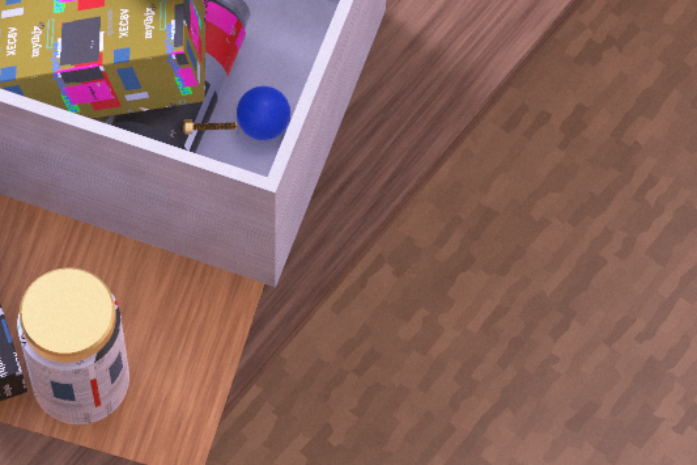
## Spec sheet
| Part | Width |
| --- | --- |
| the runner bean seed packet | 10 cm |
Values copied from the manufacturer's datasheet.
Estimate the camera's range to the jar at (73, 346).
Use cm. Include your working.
True size ≈ 7.0 cm
Edge pixels: (24, 358), (122, 334)
Apparent size = sqrt((122 - 24)^2 + (358 - 334)^2) = 101 px
Focal length ≈ 2340 px
Depth = focal length * true size / apparent size = 2340 * 7.0 / 101 = 162.2 cm
